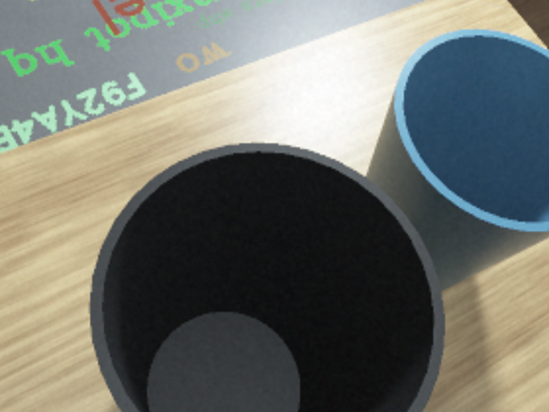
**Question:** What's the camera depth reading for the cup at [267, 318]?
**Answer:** 0.289 m

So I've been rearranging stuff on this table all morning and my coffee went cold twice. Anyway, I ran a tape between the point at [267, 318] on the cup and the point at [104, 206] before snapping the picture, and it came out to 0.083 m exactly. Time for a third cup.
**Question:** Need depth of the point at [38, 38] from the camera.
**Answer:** 0.34 m

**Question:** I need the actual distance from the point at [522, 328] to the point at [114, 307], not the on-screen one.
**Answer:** 0.193 m

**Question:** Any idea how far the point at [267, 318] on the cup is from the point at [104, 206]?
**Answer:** 0.083 m

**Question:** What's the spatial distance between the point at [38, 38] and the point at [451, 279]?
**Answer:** 0.216 m

